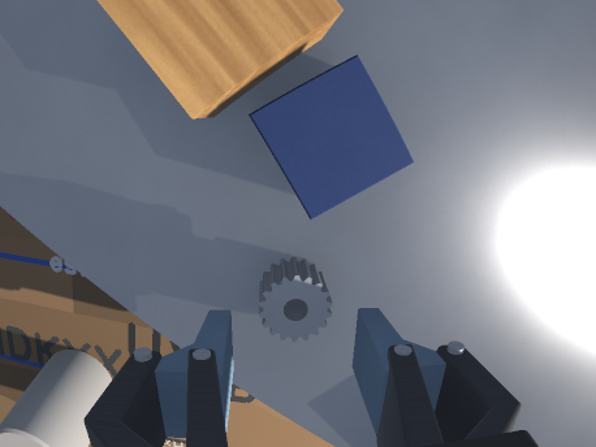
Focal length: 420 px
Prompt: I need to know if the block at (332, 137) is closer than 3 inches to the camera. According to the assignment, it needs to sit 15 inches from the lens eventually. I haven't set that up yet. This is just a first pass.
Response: no

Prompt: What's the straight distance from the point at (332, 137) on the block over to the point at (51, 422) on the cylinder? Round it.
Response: approximately 5 inches

